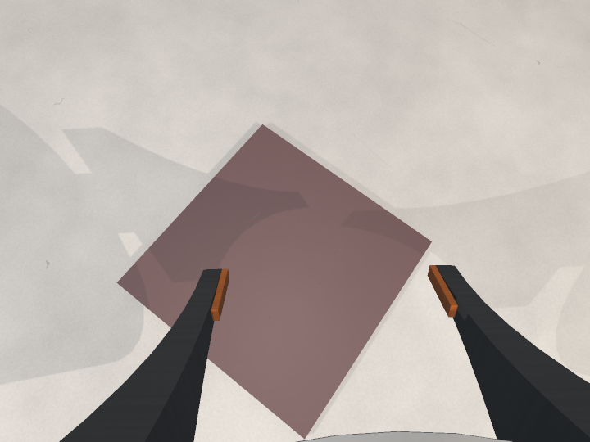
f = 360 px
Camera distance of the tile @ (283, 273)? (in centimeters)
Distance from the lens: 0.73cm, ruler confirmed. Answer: That 0.73cm doesn't fit this picture. I'd estimate 14.9cm.
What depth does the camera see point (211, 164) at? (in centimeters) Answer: 16.5cm
